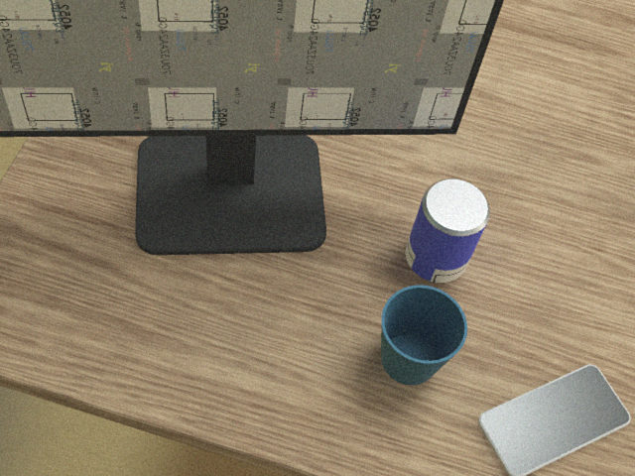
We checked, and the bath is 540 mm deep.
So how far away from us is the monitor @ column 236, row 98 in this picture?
900 mm
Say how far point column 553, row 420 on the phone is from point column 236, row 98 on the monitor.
472 mm
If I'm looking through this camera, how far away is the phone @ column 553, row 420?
925 mm
